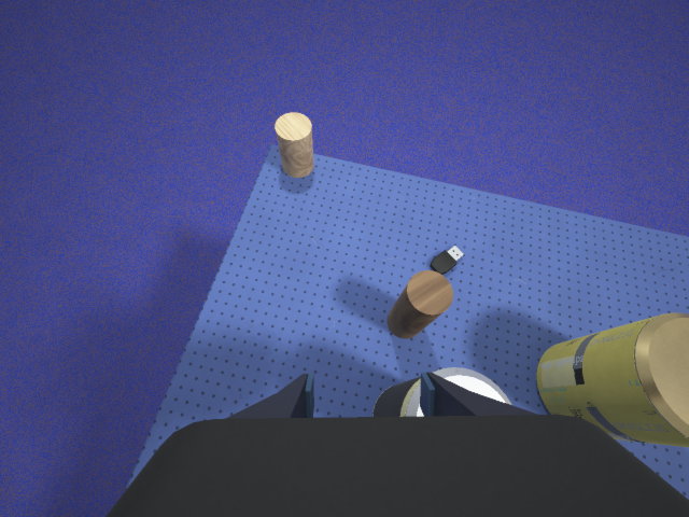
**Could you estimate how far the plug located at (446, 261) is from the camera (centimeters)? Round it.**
roughly 32cm

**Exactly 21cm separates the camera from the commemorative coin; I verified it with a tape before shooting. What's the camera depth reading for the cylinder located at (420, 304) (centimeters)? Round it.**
roughly 22cm

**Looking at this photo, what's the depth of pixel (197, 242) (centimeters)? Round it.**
roughly 117cm

